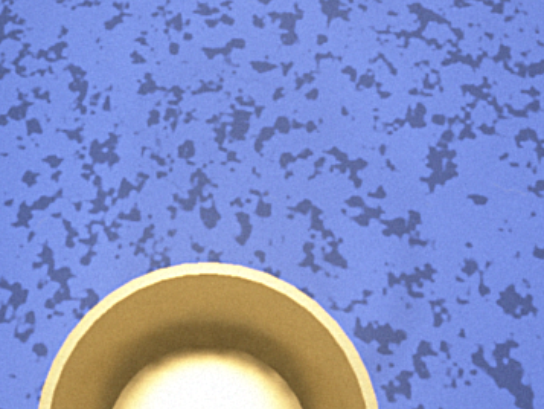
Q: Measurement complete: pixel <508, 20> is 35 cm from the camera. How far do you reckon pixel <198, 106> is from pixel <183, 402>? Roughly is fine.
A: 14 cm
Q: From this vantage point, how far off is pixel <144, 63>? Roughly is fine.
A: 32 cm
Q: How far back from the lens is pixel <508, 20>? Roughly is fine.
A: 35 cm
